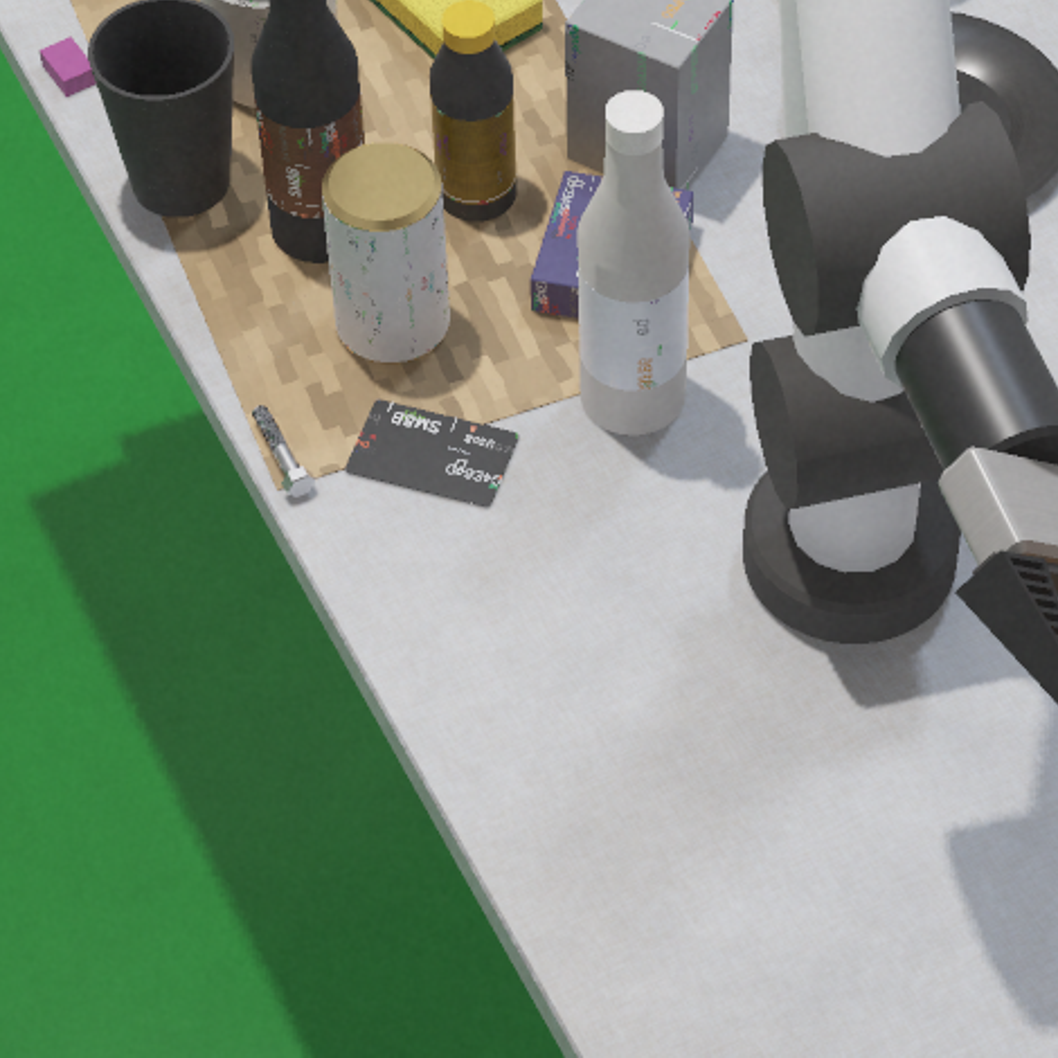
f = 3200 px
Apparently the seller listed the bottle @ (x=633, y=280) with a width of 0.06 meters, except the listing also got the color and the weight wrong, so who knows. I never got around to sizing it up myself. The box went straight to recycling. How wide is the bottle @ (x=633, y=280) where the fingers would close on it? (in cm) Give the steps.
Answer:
Depth ≈ 170.1 cm
Opposite edges: (579, 262), (687, 262)
Span in the image = 687 - 579 = 108 px
Actual span = depth * span in the image / focal length = 170.1 * 108 / 3200 = 5.7 cm
